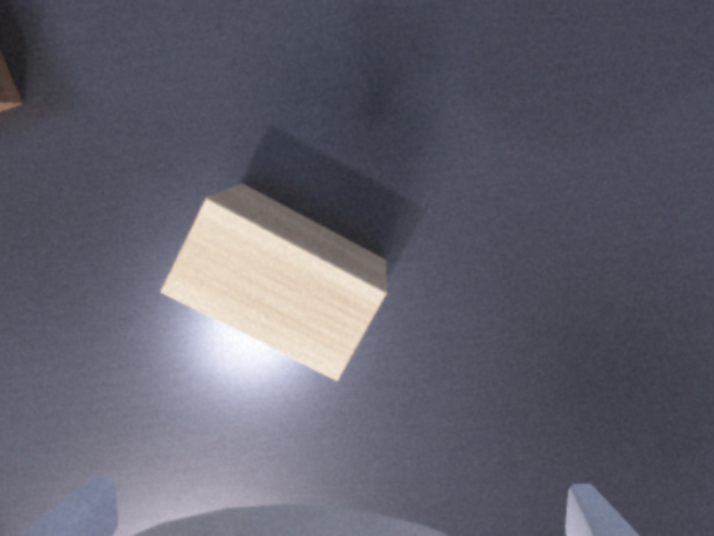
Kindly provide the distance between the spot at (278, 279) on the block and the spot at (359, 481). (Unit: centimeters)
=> 13.5 cm
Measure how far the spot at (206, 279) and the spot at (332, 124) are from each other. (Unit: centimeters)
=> 9.3 cm
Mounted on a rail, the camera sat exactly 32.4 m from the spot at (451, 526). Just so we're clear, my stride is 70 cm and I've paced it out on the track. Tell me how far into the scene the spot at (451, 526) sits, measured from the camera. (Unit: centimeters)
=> That 32.4 m doesn't fit this picture. I'd estimate 32.4 cm.
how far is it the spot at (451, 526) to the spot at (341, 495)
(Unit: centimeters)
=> 5.8 cm
